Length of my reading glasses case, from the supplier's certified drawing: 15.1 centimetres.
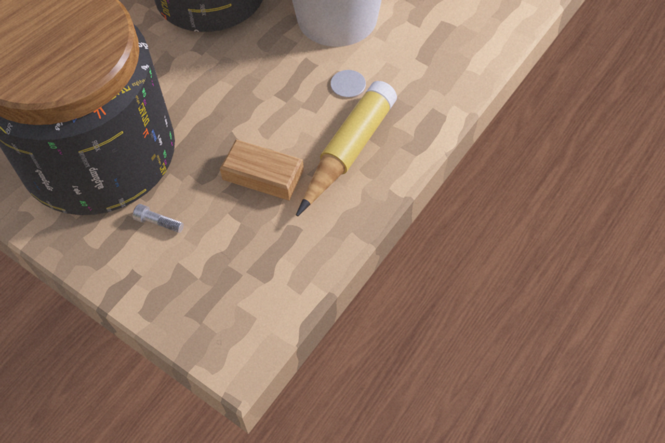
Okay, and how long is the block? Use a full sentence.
Along its longest axis, the block measures 4.2 centimetres.
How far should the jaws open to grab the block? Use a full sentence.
Measured across, the block comes to 2.4 centimetres.
